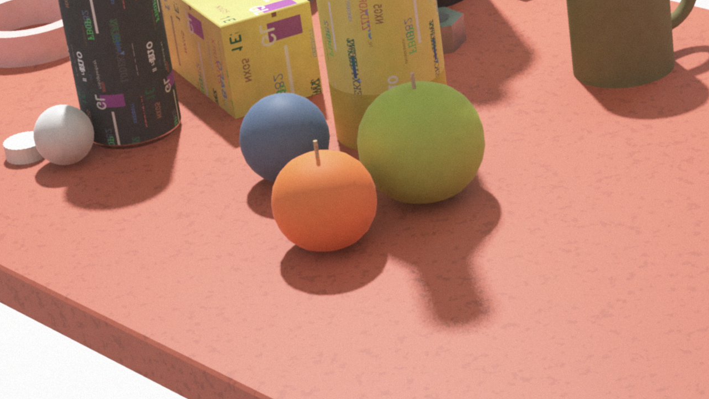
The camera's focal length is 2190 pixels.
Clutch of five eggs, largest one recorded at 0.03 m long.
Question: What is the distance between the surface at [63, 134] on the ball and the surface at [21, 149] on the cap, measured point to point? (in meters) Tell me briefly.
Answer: 0.04 m or so.

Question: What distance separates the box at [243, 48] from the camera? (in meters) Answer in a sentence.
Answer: The depth is 1.46 m.

